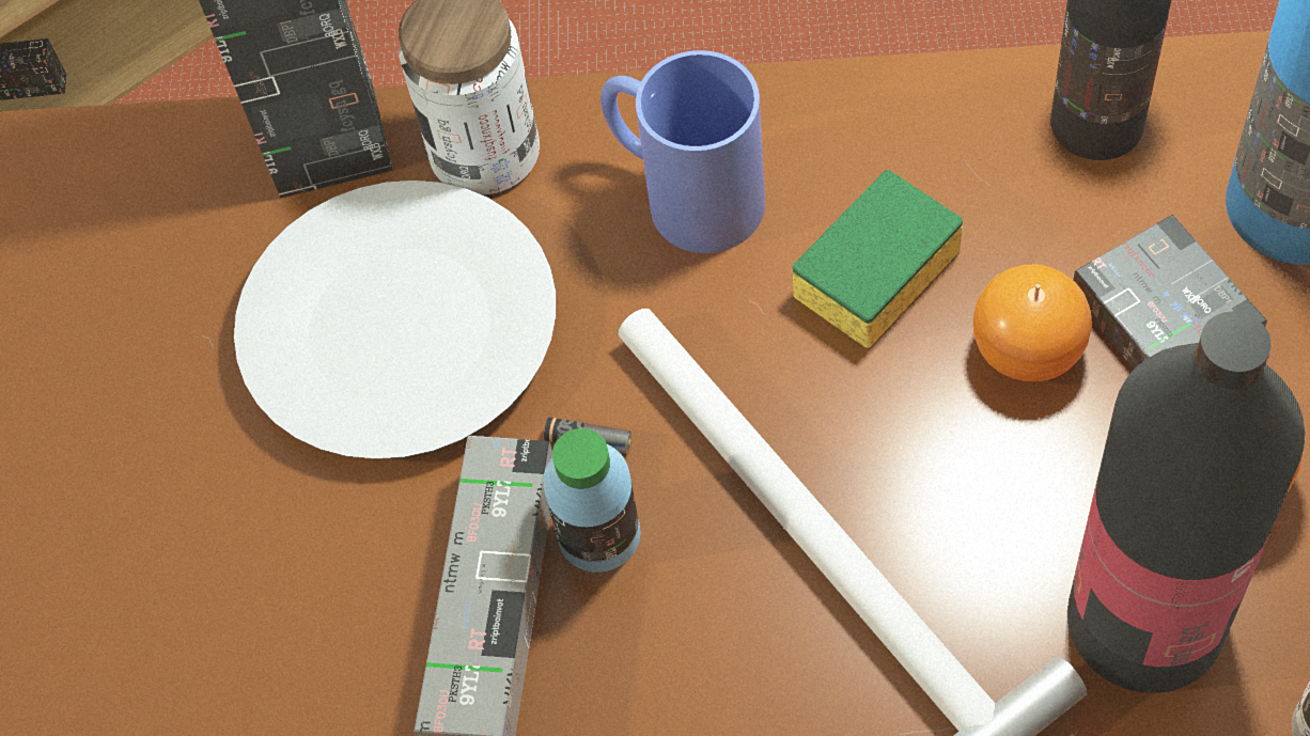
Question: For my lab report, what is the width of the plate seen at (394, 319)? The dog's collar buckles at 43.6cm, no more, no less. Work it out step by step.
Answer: Distance ≈ 127.3 cm
Edges: (242, 376), (547, 262)
Apparent size = √((547 − 242)² + (376 − 262)²) = 326 px
Focal length ≈ 2100 px
Physical size = distance × apparent size / focal length = 127.3 × 326 / 2100 = 19.8 cm
